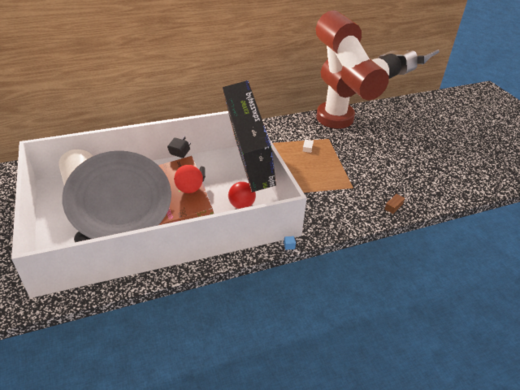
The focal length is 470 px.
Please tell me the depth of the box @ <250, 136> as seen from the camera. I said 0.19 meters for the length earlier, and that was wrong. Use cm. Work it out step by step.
Real span ≈ 25.6 cm
Edge pixels: (235, 84), (267, 188)
Apparent span = √((267 - 235)² + (188 - 84)²) = 109 px
Depth = focal length · real span / apparent span = 470 · 25.6 / 109 = 110.4 cm
